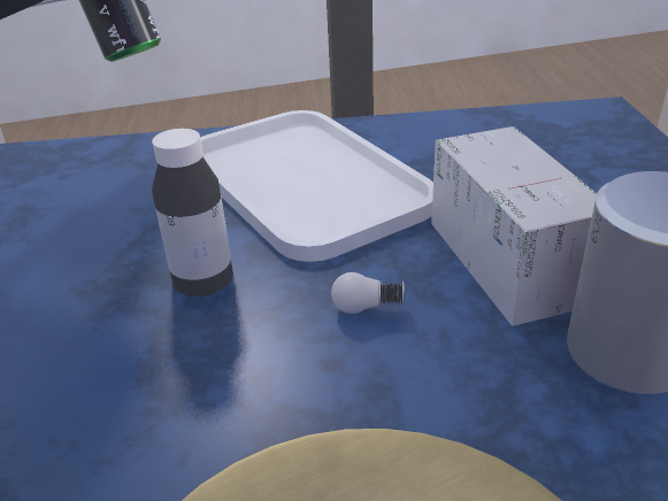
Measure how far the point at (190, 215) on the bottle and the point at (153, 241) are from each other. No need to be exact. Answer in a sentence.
A string stretched from the point at (190, 215) on the bottle to the point at (153, 241) would measure 11 centimetres.

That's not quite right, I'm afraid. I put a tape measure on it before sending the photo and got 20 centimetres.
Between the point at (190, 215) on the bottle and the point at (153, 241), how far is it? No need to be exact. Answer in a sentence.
The direct distance between the point at (190, 215) on the bottle and the point at (153, 241) works out to 20 centimetres.

